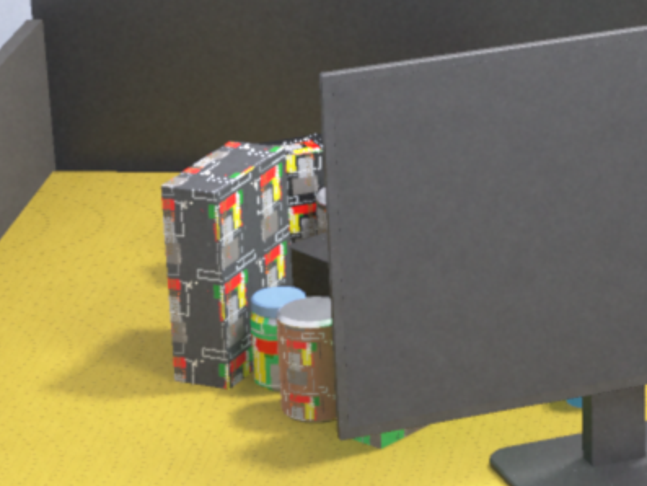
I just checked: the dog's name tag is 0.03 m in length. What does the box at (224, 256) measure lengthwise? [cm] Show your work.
Depth ≈ 298.0 cm
Opposite edges: (221, 148), (235, 384)
Span in the image = √((235 - 221)² + (384 - 148)²) = 236 px
Focal length ≈ 2870 px
True span = depth × span in the image / focal length = 298.0 × 236 / 2870 = 24.5 cm
